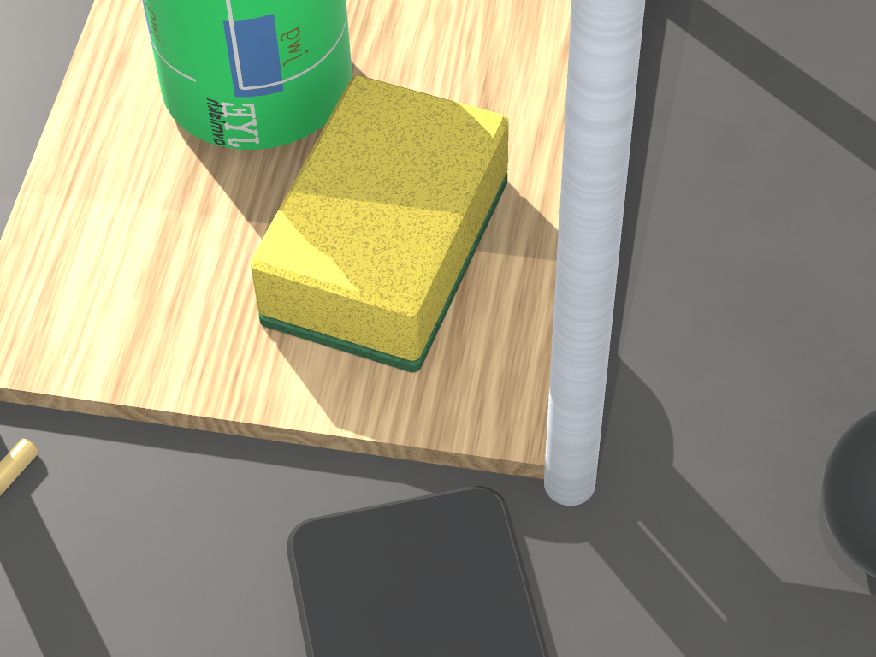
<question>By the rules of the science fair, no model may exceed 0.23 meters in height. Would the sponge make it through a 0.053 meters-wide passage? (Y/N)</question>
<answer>N</answer>
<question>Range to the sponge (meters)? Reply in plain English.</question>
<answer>The sponge is at a depth of 0.607 meters.</answer>
